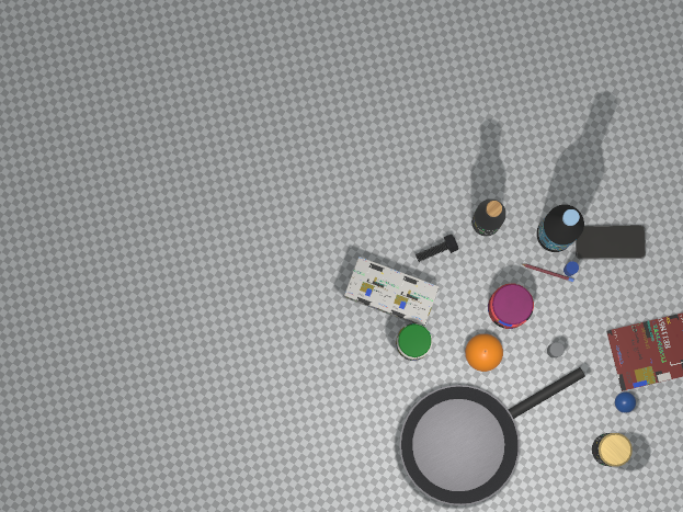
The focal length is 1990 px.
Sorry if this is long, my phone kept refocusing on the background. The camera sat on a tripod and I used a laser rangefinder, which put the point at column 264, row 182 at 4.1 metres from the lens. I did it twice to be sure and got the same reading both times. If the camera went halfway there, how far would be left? 2.05 metres
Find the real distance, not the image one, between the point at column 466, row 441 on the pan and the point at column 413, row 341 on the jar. roughly 0.25 metres
